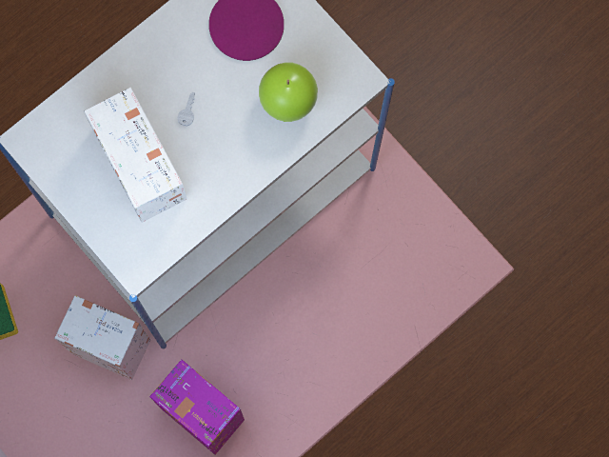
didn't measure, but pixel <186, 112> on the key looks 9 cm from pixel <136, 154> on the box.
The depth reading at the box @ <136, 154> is 158 cm.
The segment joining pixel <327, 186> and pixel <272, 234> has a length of 11 cm.
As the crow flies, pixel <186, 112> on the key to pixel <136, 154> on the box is 11 cm.
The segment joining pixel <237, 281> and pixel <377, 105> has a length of 104 cm.
